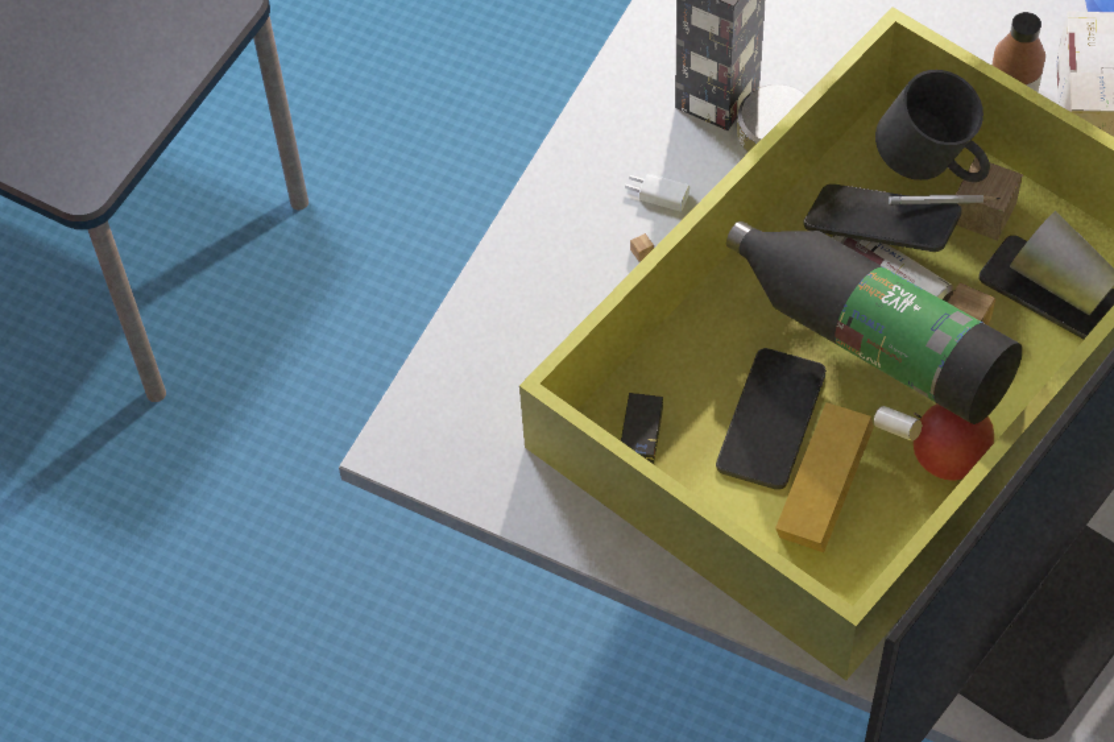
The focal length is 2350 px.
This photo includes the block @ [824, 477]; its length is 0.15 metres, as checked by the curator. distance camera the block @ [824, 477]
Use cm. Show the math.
Real span ≈ 15.0 cm (given)
Endpoints: (798, 543), (851, 411)
Span in the image = sqrt((851 - 798)^2 + (543 - 411)^2) = 142 px
Depth = focal length * real span / span in the image = 2350 * 15.0 / 142 = 248.2 cm
